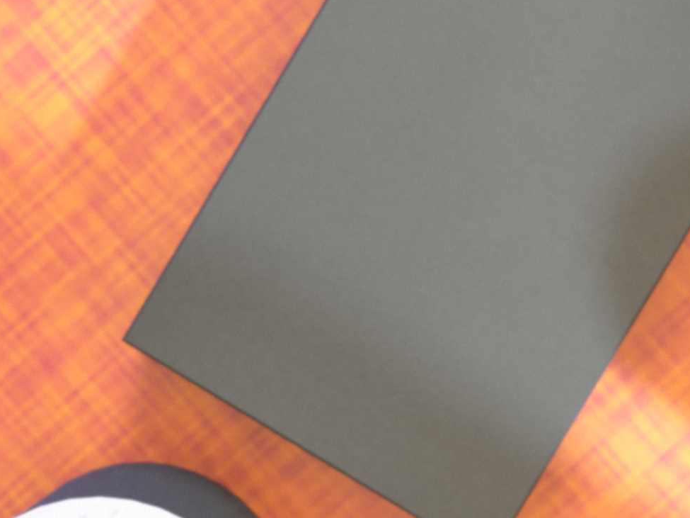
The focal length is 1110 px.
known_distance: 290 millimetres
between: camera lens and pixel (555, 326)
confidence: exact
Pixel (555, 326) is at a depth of 290 millimetres.
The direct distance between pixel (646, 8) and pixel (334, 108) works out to 86 millimetres.
